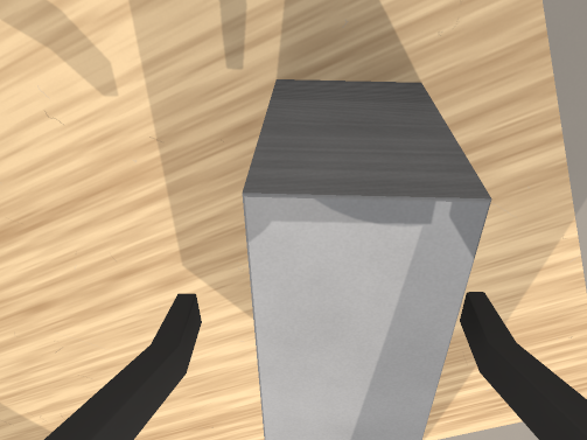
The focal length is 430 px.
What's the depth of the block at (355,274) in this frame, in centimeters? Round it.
10 cm
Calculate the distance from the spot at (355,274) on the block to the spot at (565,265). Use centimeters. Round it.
14 cm
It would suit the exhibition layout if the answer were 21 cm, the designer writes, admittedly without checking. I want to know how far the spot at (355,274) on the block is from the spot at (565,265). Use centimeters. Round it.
14 cm
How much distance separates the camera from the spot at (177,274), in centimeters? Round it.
21 cm
